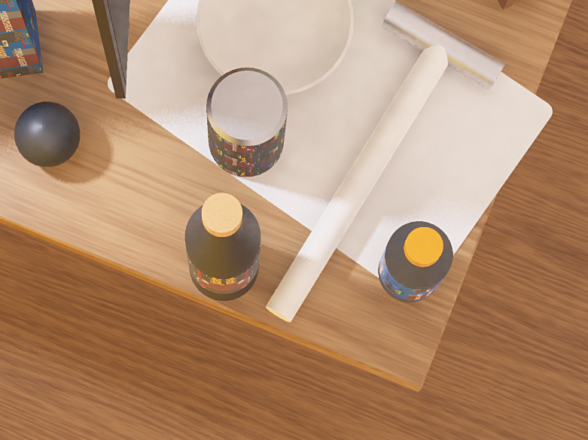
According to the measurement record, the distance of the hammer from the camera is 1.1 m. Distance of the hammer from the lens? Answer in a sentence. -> The range from the camera to the hammer is 1.1 m.
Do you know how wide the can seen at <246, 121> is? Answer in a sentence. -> Width-wise, the can seen at <246, 121> comes in at 0.05 m.
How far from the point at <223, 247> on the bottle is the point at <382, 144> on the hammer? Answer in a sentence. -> The 3D distance between the point at <382, 144> on the hammer and the point at <223, 247> on the bottle comes to 0.17 m.
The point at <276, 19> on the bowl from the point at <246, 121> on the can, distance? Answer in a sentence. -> Measured point to point, the point at <276, 19> on the bowl and the point at <246, 121> on the can are 0.12 m apart.
